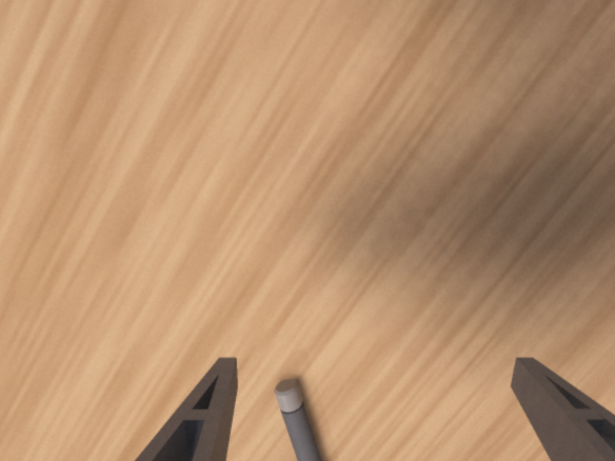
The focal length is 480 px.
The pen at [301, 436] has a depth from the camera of 19 cm.
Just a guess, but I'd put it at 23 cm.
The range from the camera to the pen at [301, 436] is 19 cm.
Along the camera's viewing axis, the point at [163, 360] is 18 cm out.
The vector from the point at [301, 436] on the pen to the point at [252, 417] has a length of 2 cm.
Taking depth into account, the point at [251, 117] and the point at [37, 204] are 8 cm apart.
